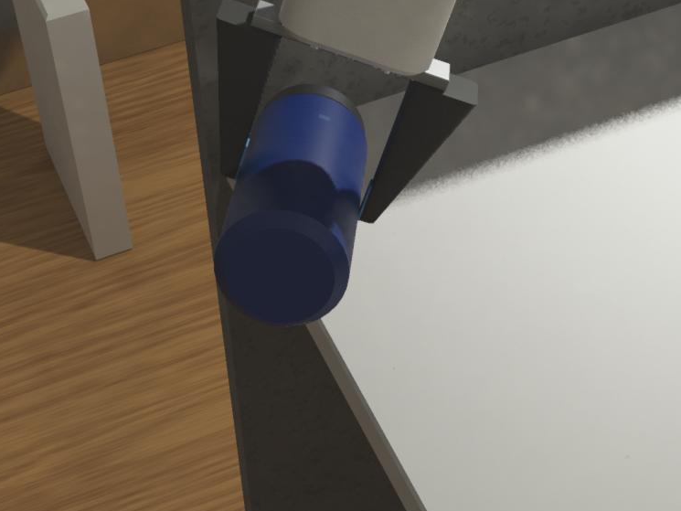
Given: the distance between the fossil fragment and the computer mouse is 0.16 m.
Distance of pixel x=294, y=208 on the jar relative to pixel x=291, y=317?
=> 0.053 m
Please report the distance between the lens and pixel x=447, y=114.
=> 0.73 m
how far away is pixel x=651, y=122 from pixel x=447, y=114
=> 0.284 m
